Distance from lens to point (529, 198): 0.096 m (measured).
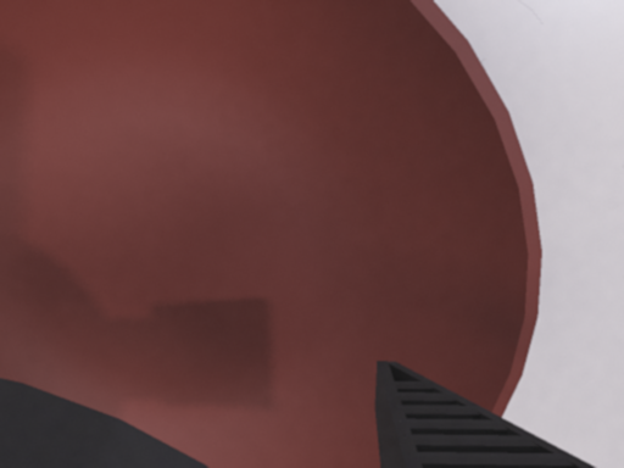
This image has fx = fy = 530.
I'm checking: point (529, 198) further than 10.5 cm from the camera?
no
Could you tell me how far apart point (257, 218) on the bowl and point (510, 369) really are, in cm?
roughly 6.4 cm
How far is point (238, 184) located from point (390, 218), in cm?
roughly 3.5 cm
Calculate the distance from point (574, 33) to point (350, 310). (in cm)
roughly 7.9 cm
